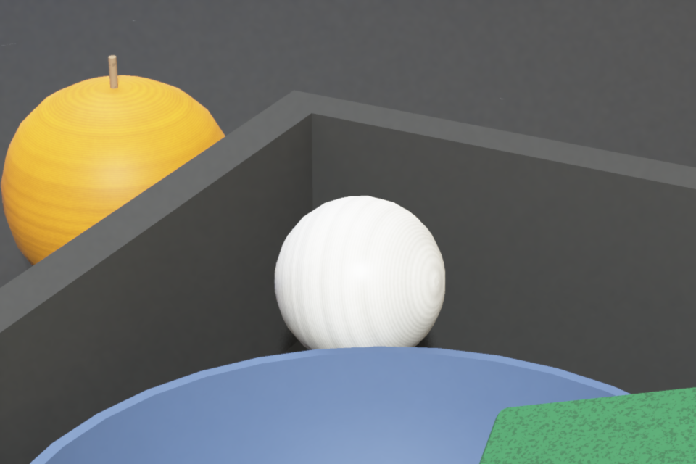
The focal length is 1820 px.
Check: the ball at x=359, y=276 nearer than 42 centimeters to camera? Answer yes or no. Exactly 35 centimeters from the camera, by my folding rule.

yes

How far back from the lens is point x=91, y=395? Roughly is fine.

37 centimeters from the camera.

